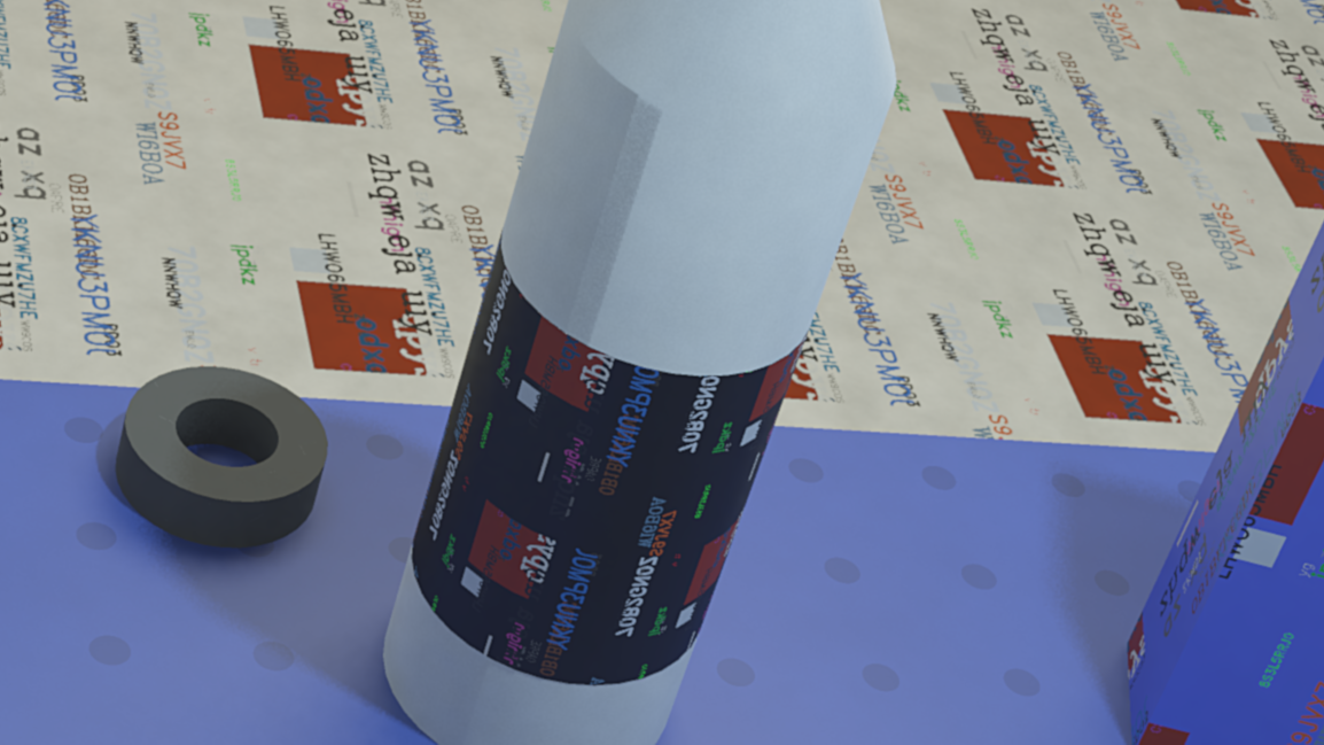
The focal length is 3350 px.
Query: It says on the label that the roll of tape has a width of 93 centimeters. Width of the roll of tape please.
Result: I think there's been a mix-up: it looks like 6.1 centimeters, not 93 centimeters.
